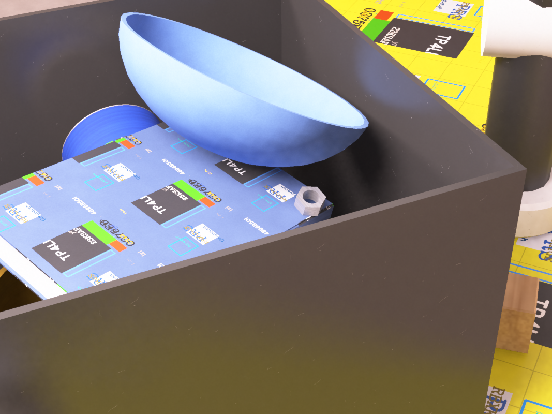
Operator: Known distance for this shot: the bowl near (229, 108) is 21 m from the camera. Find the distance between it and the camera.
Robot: Roughly 20.6 inches. The 21 m figure must have the wrong number or unit.
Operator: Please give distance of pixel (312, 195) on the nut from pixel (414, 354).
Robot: Around 4.5 inches.
